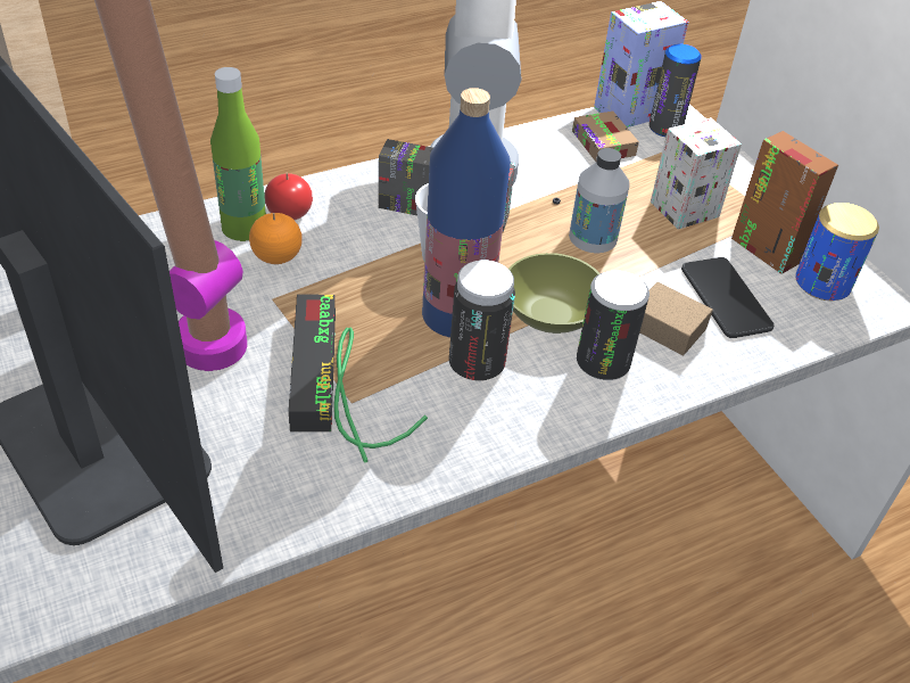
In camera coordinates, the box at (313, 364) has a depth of 46 in.
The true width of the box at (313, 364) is 2 in.
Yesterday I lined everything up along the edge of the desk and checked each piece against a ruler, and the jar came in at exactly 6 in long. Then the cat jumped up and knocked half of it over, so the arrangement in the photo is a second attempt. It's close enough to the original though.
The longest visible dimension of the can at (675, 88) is 6 in.
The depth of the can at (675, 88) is 65 in.
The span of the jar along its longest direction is 6 in.
